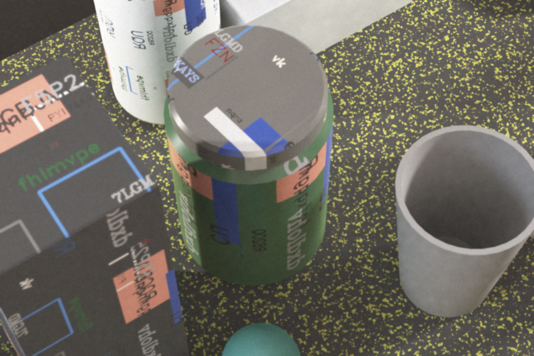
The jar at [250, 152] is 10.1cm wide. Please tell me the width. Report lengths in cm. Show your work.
Real span ≈ 10.1 cm (given)
Answer: 10.1 cm
